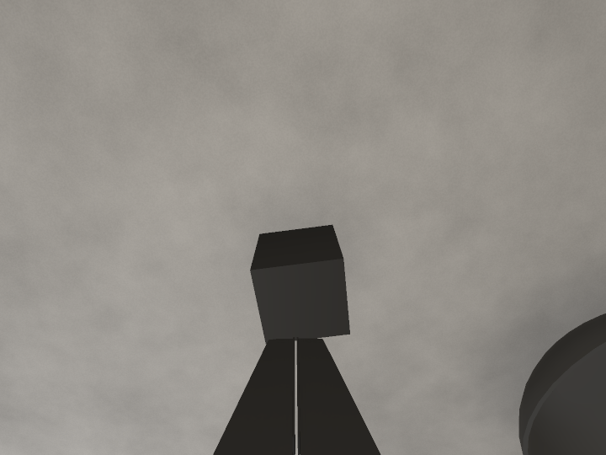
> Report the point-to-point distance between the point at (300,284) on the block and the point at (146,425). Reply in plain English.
A straight line from the point at (300,284) on the block to the point at (146,425) would be 18.4 centimeters long.
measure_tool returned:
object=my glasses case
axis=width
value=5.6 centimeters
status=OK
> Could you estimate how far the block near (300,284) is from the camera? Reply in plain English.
The camera depth at the block near (300,284) is 14.1 centimeters.
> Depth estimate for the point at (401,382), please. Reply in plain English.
The point at (401,382) is at a depth of 22 centimeters.
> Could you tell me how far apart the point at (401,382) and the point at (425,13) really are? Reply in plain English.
The segment joining the point at (401,382) and the point at (425,13) has a length of 21.9 centimeters.
